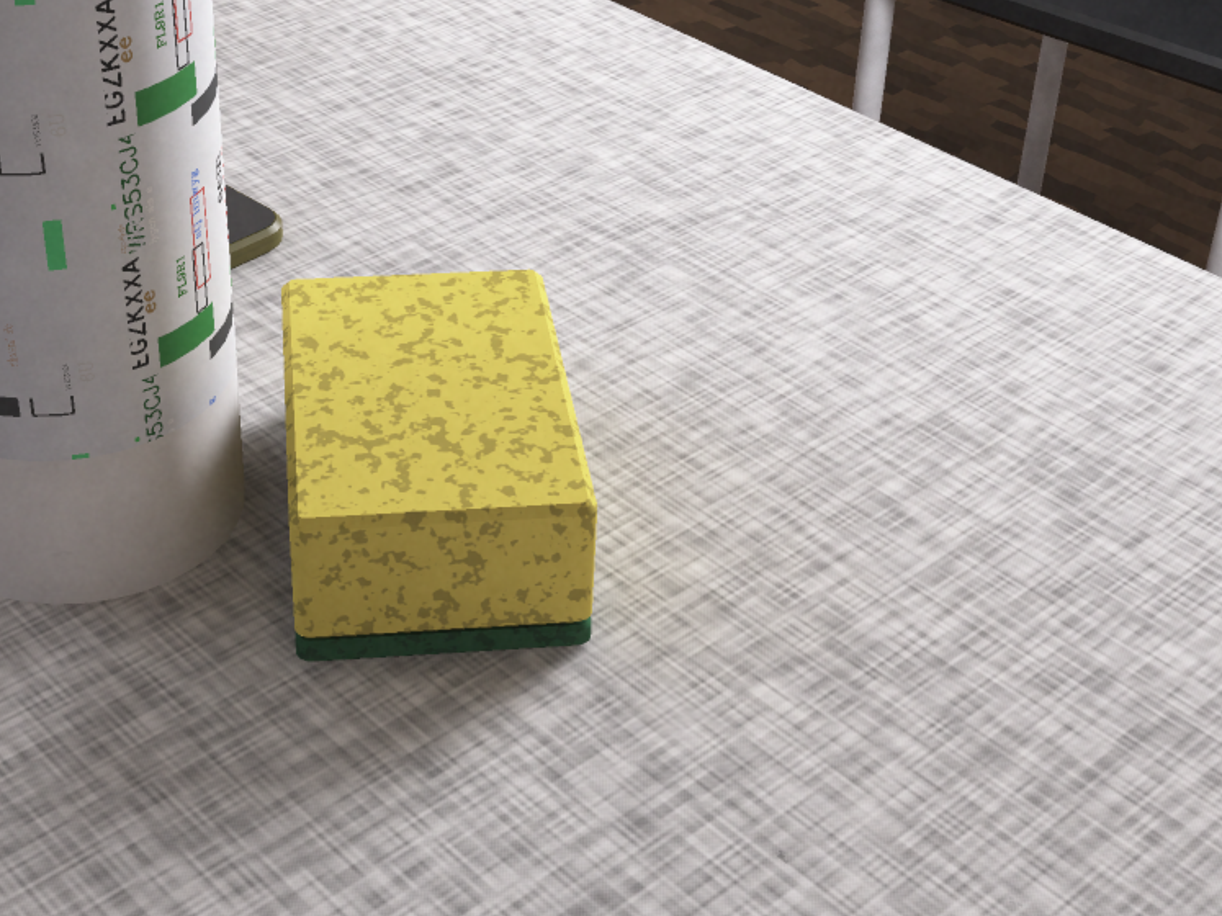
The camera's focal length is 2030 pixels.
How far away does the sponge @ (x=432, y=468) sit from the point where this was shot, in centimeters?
43.7 cm
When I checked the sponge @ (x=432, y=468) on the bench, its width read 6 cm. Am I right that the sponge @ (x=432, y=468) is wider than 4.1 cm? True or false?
true
